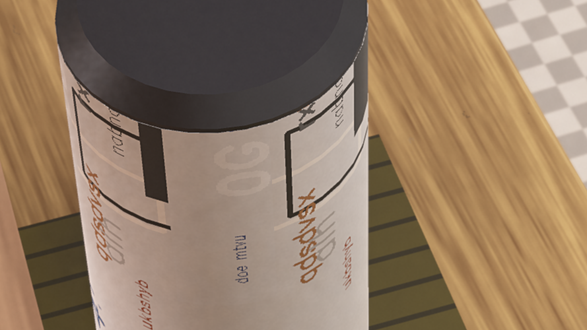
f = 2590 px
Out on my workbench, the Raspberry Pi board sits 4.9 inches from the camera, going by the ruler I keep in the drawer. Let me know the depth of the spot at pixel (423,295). 22.1 inches
